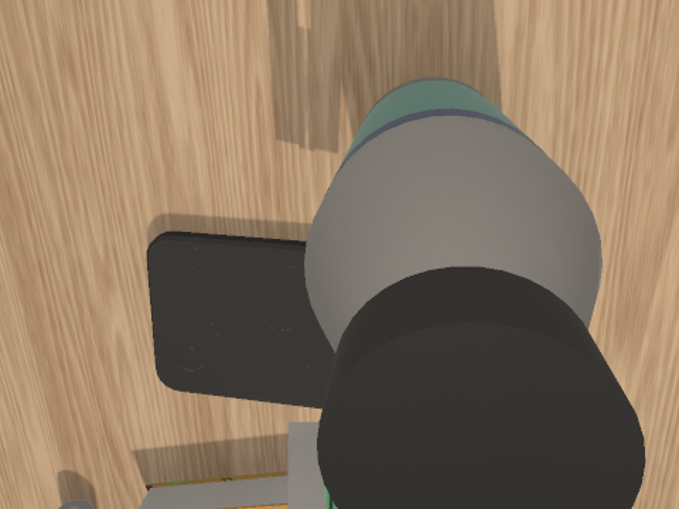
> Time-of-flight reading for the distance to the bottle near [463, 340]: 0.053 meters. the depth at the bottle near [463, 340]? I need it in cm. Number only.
5.3
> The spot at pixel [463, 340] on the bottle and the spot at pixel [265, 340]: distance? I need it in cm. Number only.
17.9
